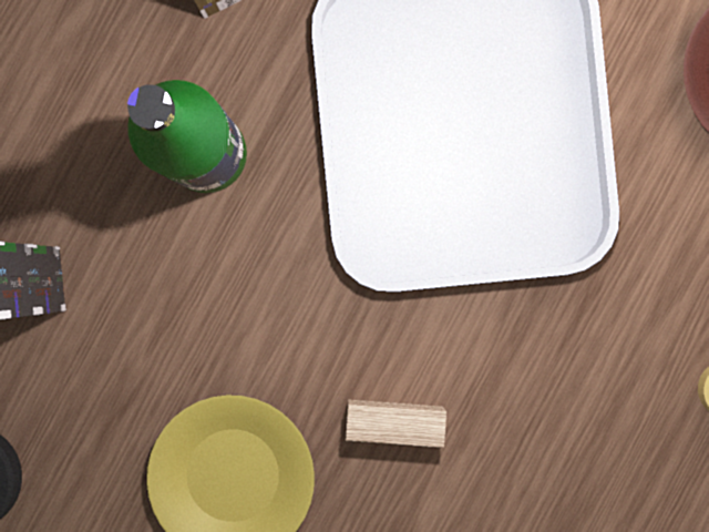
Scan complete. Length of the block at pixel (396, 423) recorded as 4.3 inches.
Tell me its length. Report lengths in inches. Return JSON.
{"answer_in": 4.3}

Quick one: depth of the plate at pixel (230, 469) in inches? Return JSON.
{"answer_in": 51.6}

